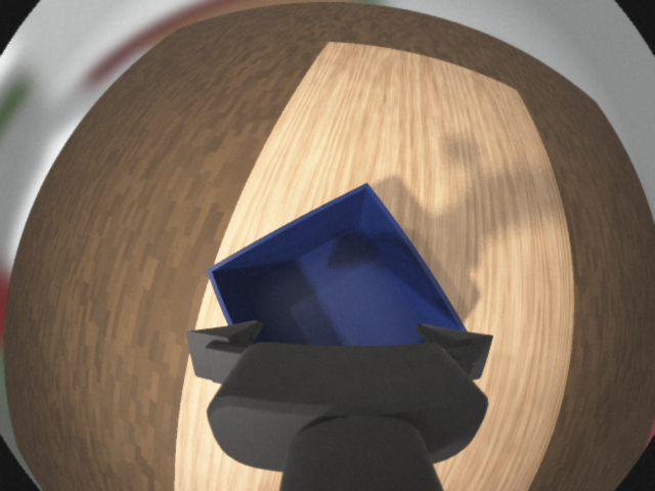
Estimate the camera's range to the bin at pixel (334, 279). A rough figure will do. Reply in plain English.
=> 23 centimetres.
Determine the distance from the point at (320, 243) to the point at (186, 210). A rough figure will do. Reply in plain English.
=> That's roughly 111 centimetres.
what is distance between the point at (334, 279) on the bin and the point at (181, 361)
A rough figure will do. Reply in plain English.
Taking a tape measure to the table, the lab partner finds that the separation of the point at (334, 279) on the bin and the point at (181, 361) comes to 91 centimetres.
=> Using the given value, 91 centimetres.
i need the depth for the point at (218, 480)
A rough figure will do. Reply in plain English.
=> 14 centimetres.
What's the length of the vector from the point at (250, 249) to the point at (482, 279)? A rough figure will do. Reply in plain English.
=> 22 centimetres
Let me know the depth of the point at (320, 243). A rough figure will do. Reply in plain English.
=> That's 22 centimetres.
